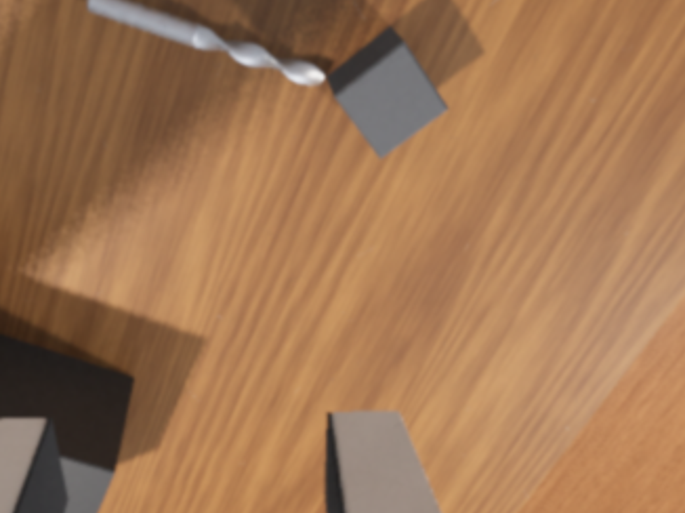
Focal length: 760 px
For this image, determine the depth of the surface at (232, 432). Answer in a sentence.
The camera is 44 centimeters from the surface at (232, 432).

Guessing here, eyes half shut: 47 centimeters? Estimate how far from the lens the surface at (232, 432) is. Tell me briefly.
About 44 centimeters from the camera.

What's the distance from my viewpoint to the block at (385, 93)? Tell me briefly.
Close to 33 centimeters.

